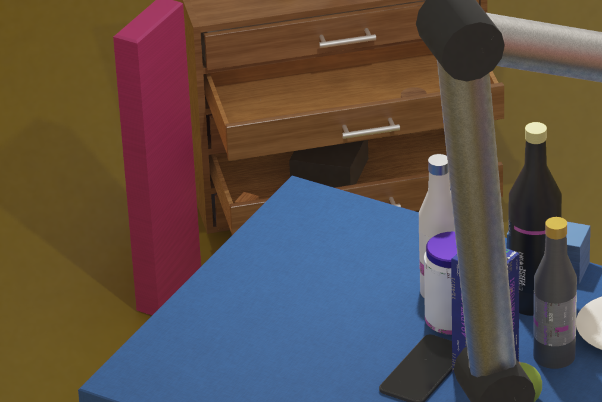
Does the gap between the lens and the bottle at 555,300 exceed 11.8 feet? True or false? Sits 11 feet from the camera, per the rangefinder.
False.
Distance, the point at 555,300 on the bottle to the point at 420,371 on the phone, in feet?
0.6
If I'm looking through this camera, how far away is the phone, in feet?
11.2
